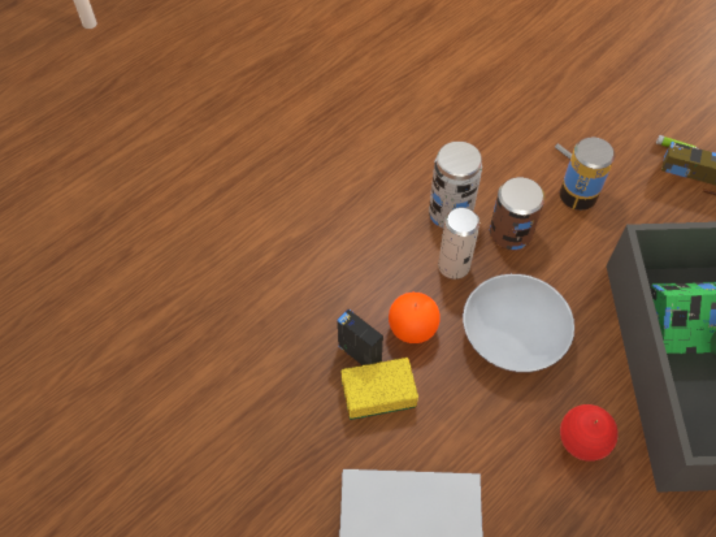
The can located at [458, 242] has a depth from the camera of 123 centimeters.
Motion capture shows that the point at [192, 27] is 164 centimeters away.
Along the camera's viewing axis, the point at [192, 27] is 164 centimeters out.
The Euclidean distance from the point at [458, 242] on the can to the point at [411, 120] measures 37 centimeters.
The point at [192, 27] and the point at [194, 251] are 54 centimeters apart.
